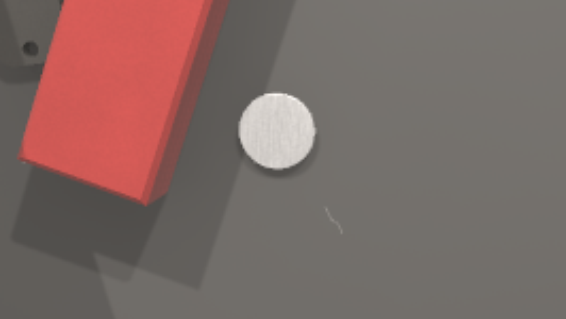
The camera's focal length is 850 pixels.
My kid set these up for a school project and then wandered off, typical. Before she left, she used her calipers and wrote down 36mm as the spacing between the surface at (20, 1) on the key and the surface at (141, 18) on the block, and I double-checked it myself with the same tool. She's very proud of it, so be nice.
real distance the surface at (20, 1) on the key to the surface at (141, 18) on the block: 36mm
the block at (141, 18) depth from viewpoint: 183mm
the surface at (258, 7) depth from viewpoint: 195mm
